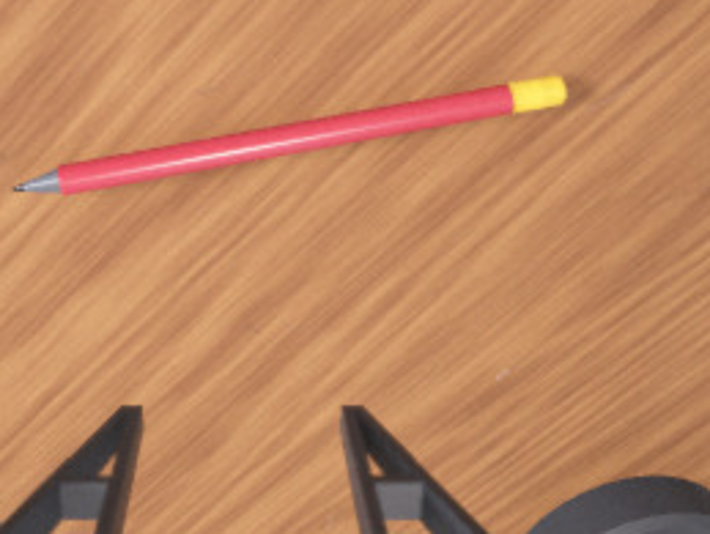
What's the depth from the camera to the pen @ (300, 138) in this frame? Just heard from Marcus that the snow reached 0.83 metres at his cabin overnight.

The camera is 0.205 metres from the pen @ (300, 138).

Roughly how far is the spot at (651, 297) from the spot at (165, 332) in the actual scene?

Somewhere around 0.151 metres.

